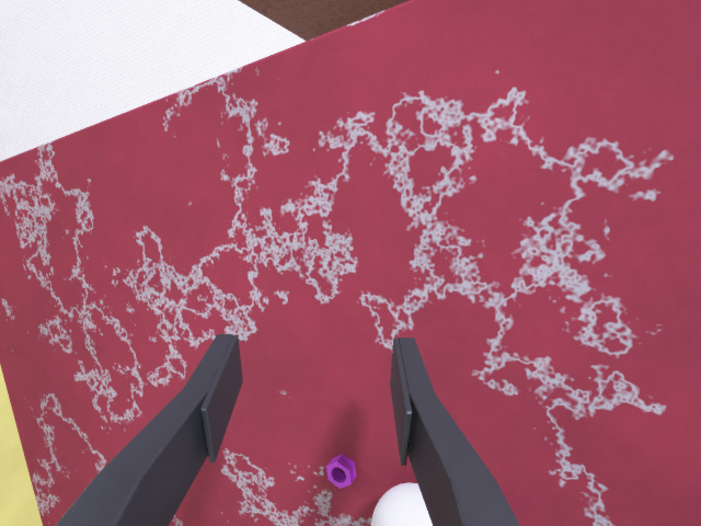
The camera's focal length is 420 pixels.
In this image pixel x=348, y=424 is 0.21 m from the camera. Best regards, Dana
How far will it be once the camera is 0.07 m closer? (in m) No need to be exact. 0.14
